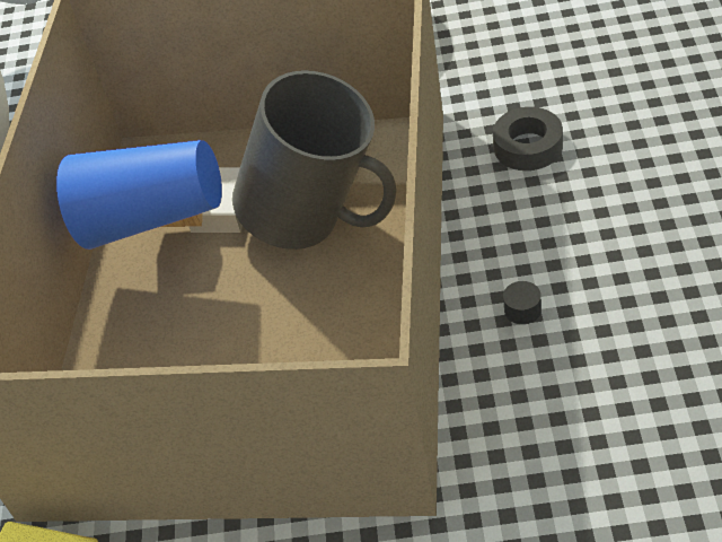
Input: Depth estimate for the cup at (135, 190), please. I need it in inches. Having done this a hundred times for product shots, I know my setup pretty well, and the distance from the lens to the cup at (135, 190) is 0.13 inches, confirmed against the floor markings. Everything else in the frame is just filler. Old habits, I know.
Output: That 0.13 inches doesn't fit this picture. I'd estimate 35.5 inches.
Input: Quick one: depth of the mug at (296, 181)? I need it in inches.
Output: ~36 inches
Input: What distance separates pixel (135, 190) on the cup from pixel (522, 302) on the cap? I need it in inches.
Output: ~11.7 inches
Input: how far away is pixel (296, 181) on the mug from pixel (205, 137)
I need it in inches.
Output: ~8.5 inches
